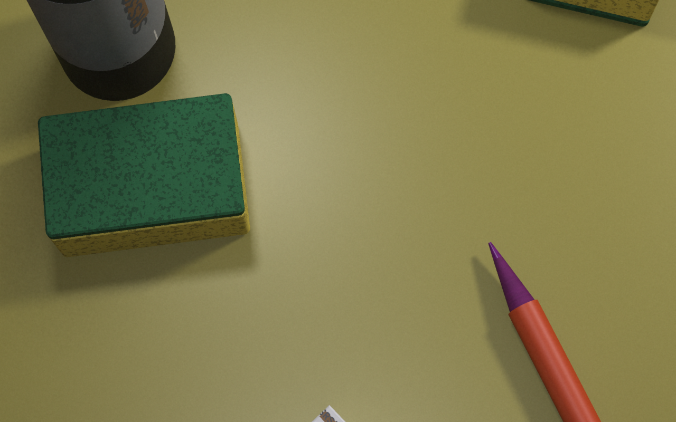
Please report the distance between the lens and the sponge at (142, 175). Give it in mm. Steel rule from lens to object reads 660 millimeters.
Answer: 660
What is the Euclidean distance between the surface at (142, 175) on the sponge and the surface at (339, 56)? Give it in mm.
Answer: 126
